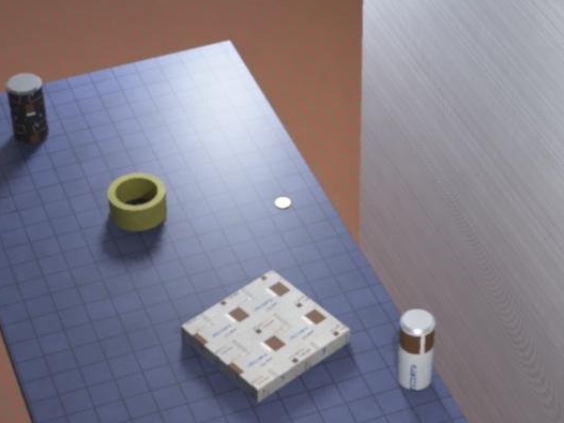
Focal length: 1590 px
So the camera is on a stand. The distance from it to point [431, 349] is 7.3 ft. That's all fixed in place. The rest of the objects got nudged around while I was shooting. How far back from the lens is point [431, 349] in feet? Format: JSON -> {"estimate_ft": 7.3}
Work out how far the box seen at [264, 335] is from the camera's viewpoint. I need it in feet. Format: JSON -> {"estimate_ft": 7.6}
